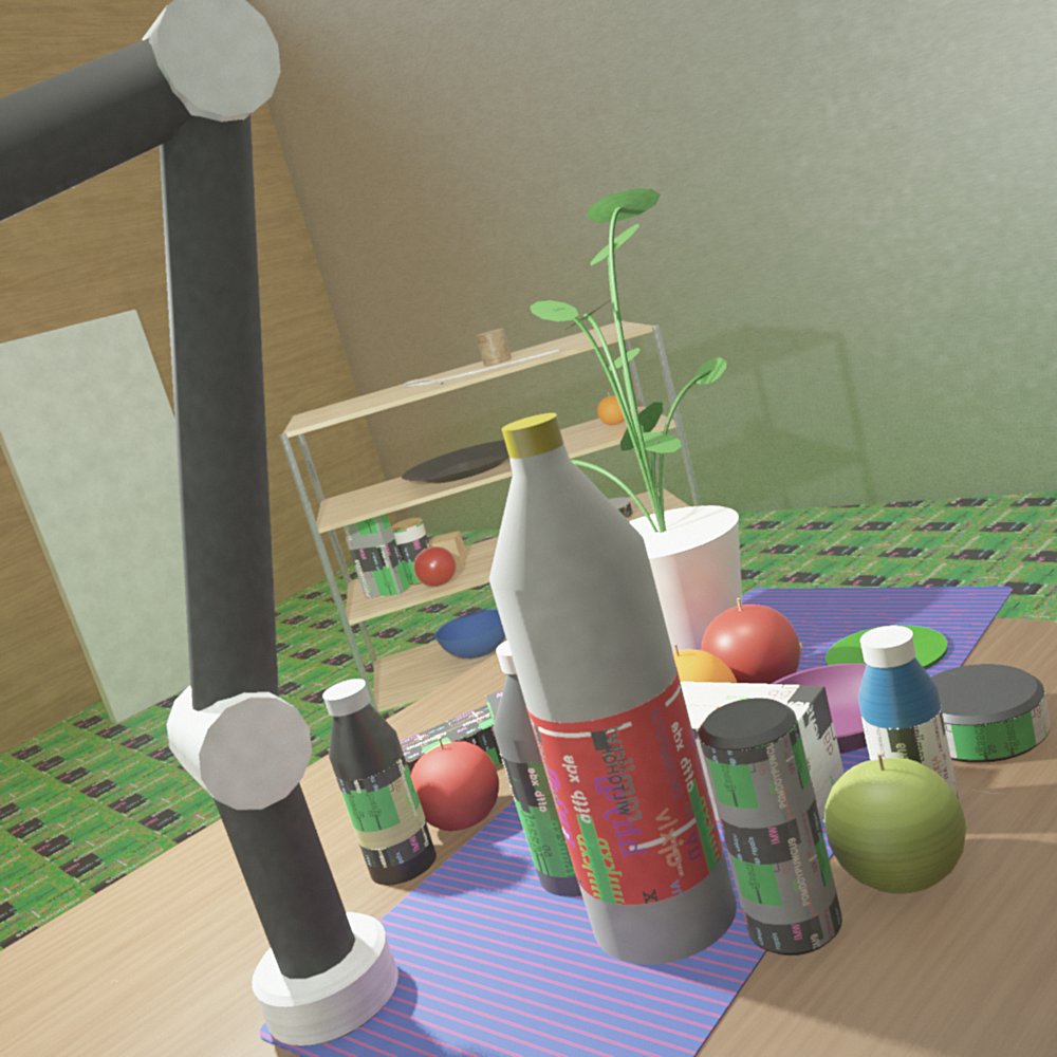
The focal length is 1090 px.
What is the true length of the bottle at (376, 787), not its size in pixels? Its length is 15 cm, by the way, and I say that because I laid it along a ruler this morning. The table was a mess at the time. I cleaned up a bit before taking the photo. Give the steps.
Actual size ~ 15.0 cm, as given
No estimate is needed, so the answer is 15.0 cm.
